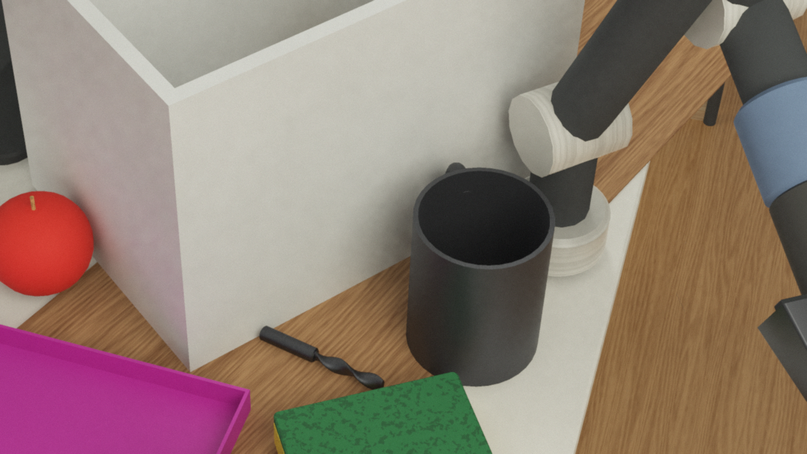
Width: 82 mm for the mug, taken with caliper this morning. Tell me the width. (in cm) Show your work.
Actual span ≈ 8.2 cm (as stated)
Answer: 8.2 cm
